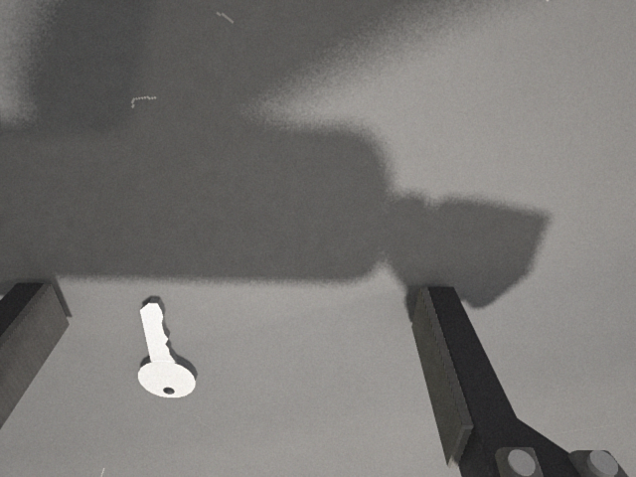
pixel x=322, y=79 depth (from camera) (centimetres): 9
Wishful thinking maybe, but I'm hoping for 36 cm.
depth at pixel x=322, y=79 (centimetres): 9
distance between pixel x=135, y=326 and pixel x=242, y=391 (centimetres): 4
